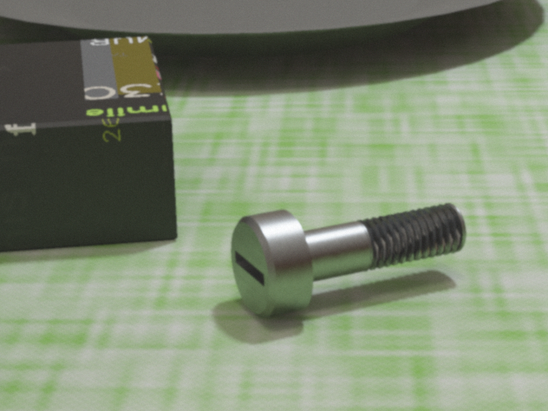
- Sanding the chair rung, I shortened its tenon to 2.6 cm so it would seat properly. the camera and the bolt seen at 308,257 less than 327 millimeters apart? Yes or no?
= yes
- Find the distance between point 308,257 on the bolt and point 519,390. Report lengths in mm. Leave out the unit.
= 45
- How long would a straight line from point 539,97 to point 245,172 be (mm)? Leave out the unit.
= 97
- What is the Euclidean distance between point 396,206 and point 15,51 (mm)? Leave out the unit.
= 99
